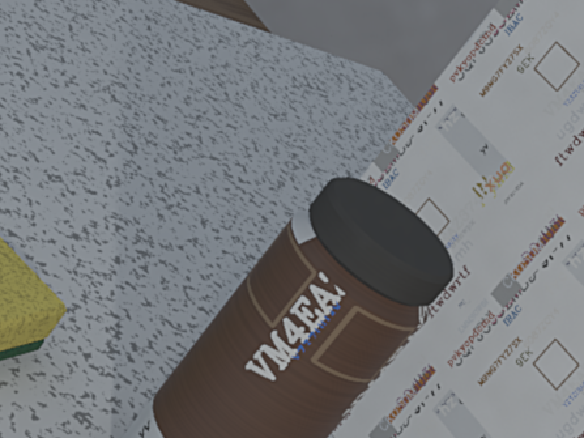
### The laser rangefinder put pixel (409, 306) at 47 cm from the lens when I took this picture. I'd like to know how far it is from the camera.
47 cm

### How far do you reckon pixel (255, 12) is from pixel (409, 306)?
286 cm

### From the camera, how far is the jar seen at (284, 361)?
46.9 cm

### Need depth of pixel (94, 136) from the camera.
69.9 cm

